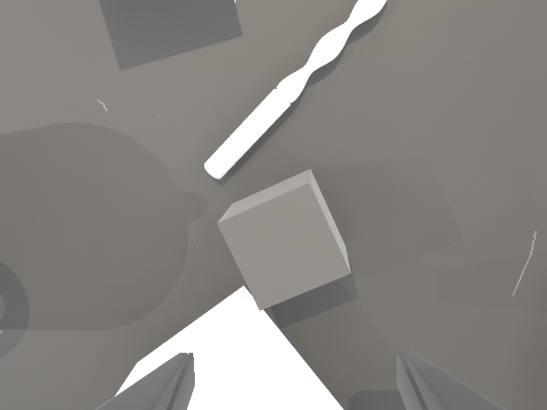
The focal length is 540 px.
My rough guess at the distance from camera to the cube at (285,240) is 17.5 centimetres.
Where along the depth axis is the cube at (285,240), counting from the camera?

17.1 centimetres

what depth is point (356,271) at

20.5 centimetres

